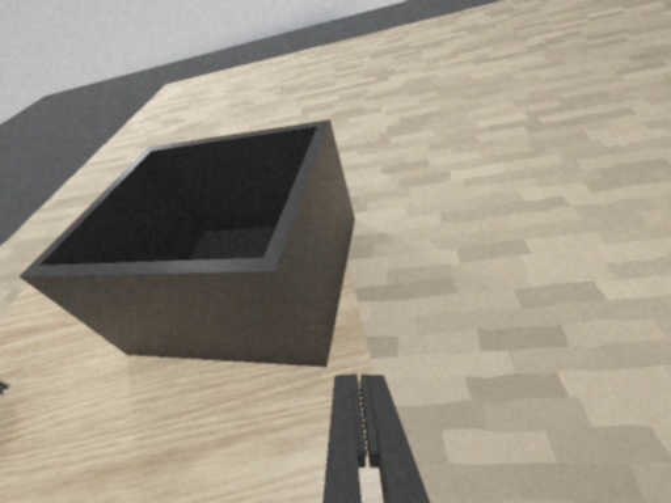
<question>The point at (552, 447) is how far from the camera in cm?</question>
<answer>14.6 cm</answer>
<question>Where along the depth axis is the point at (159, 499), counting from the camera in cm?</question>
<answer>16.7 cm</answer>
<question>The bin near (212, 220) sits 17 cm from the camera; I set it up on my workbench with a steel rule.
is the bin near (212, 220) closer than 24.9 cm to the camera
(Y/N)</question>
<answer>Y</answer>
